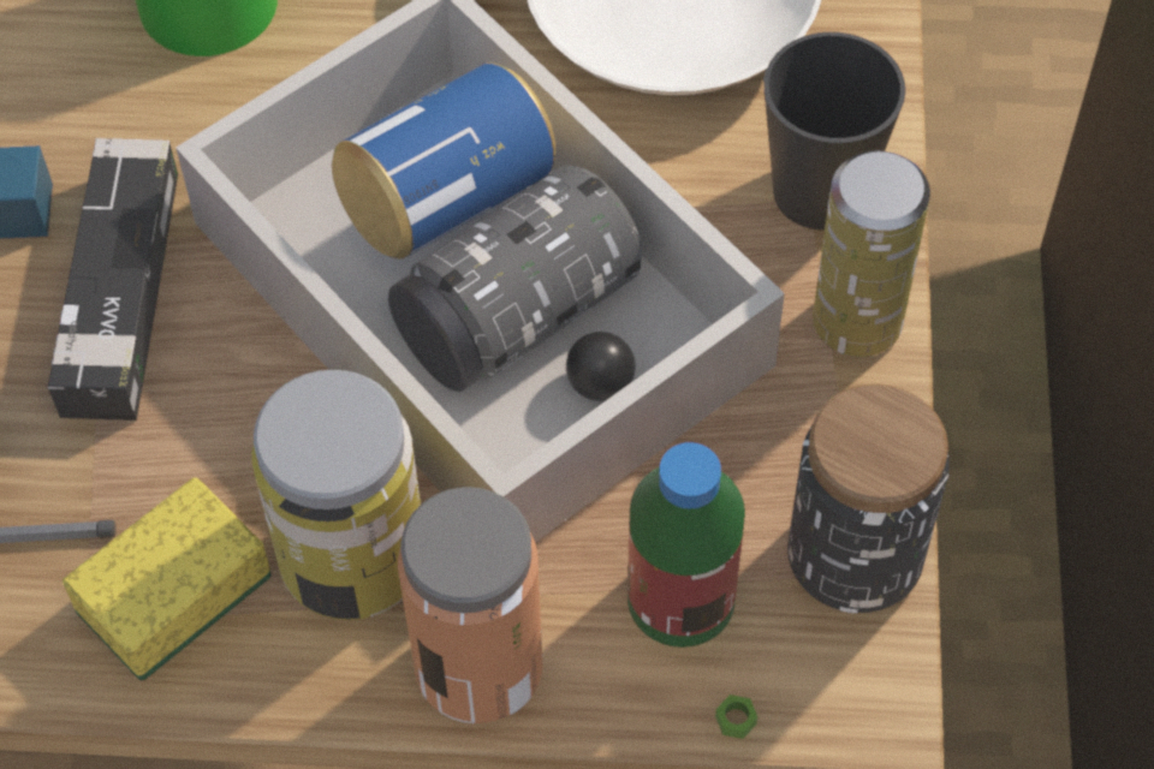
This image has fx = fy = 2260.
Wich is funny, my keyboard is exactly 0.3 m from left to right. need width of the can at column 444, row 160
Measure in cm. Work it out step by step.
Distance ≈ 126.8 cm
Edges: (412, 103), (476, 216)
Size in pixels = √((476 - 412)² + (216 - 103)²) = 130 px
Real size = distance × size in pixels / focal length = 126.8 × 130 / 2260 = 7.3 cm
